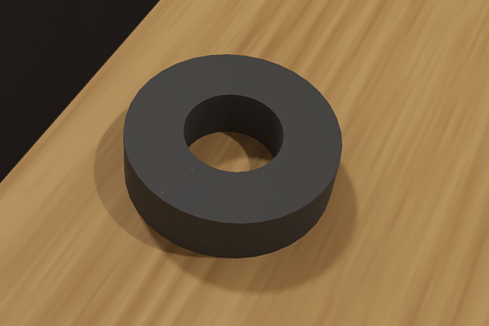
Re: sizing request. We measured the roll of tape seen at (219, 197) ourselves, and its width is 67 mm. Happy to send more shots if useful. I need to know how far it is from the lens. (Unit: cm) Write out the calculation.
Real span = 6.7 cm (your figure)
Opposite edges: (124, 156), (340, 156)
Apparent span = 340 - 124 = 216 px
Focal length: about 870 px
Distance from the camera = focal length * real span / apparent span = 870 * 6.7 / 216 = 27.0 cm
